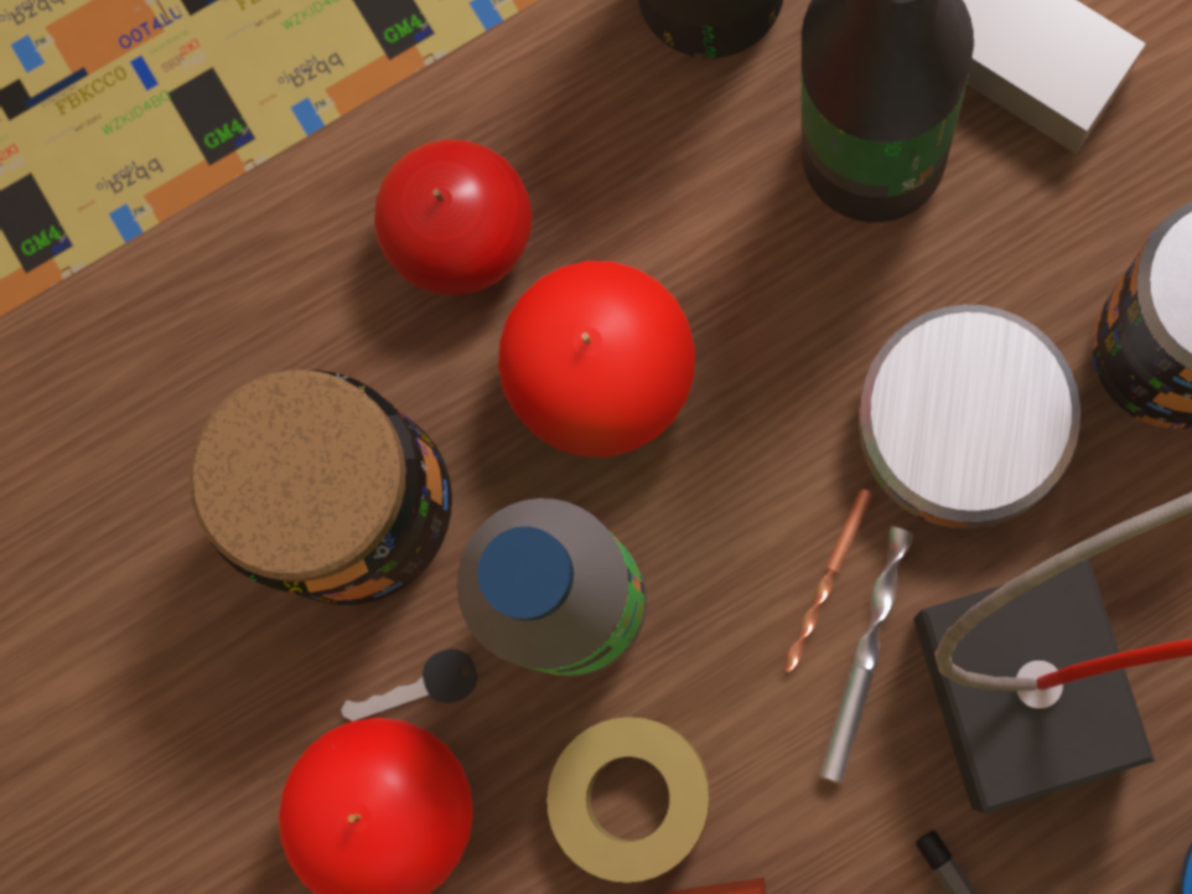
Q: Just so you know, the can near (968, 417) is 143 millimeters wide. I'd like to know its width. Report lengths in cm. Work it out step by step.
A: Physical size ≈ 14.3 cm, as given
No estimate is needed, so the answer is 14.3 cm.
